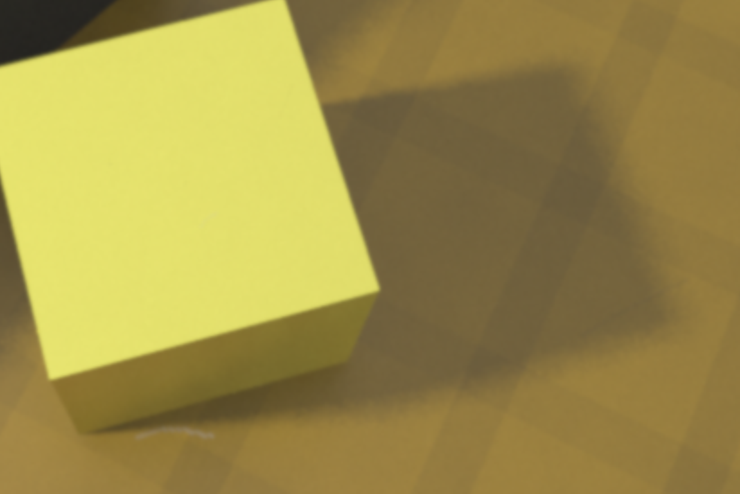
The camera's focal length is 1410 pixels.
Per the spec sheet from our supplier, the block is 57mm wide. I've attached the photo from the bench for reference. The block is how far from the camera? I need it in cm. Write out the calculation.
Physical size = 5.7 cm (from the question)
Edge pixels: (21, 255), (339, 175)
Size in the image = √((339 - 21)² + (255 - 175)²) = 328 px
Depth = focal length · physical size / size in the image = 1410 · 5.7 / 328 = 24.5 cm
